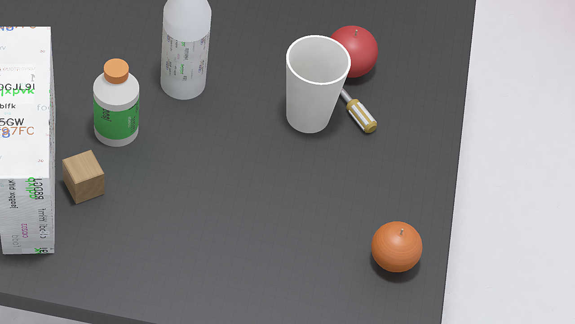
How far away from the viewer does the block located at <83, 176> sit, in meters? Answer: The block located at <83, 176> sits about 1.55 metres away.
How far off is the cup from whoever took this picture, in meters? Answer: I'd estimate 1.67 metres.
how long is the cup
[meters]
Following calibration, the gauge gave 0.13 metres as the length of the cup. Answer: 0.13 metres end to end.
